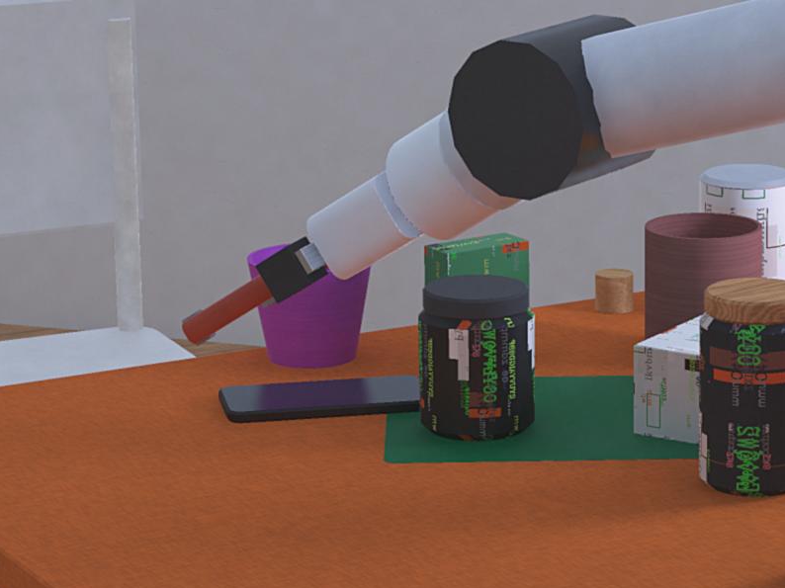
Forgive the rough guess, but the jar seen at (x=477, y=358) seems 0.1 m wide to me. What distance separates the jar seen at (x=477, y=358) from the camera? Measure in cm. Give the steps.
Physical size ≈ 7.7 cm
Endpoints: (419, 358), (534, 358)
Size in pixels = 534 - 419 = 115 px
Focal length ≈ 3460 px
Distance from the camera = focal length × physical size / size in pixels = 3460 × 7.7 / 115 = 231.7 cm
